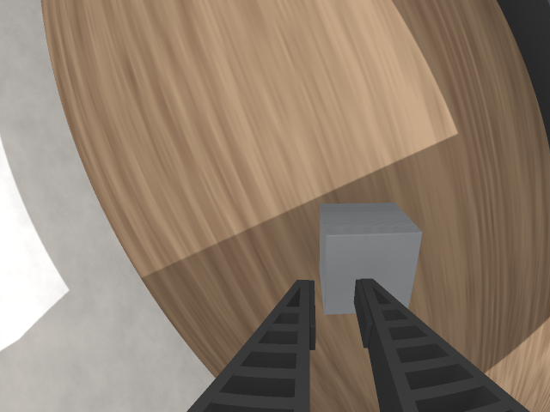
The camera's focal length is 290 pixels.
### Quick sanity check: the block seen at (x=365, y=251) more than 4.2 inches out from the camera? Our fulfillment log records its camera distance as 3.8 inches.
no

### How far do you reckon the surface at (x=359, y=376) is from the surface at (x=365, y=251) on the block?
It comes to 4.9 inches.

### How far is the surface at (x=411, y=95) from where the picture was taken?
The depth is 4.3 inches.

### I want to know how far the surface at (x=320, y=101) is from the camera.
4.5 inches from the camera.

